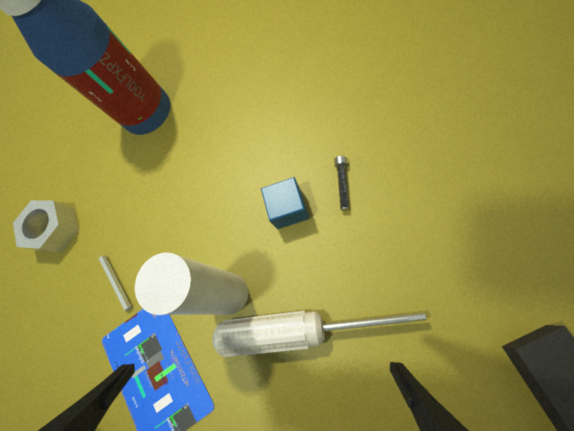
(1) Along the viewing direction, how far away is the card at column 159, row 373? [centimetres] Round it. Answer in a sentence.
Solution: Seen from the camera, the card at column 159, row 373 lies at a depth of 23 cm.
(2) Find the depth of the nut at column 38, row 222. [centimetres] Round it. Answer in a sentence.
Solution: Along the camera's viewing axis, the nut at column 38, row 222 is 28 cm out.
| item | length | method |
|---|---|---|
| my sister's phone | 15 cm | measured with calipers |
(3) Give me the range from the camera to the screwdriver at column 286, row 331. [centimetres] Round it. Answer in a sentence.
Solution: The depth of the screwdriver at column 286, row 331 is 20 cm.
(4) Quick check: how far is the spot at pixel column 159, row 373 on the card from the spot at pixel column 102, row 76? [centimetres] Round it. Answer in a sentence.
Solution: From the spot at pixel column 159, row 373 on the card to the spot at pixel column 102, row 76 it is 21 cm.
